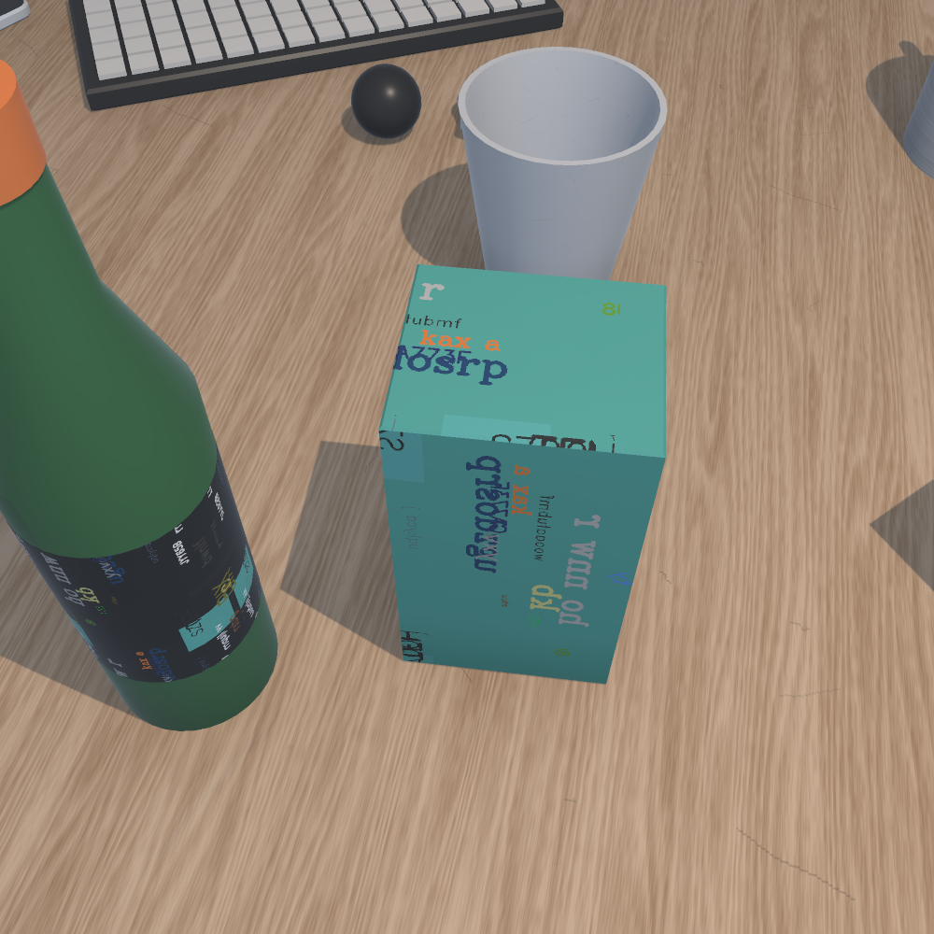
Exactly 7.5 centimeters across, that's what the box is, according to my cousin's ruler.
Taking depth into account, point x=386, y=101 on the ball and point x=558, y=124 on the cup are 11.3 centimeters apart.
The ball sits 53.7 centimeters from the camera.
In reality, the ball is 3.8 centimeters wide.
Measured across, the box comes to 7.5 centimeters.
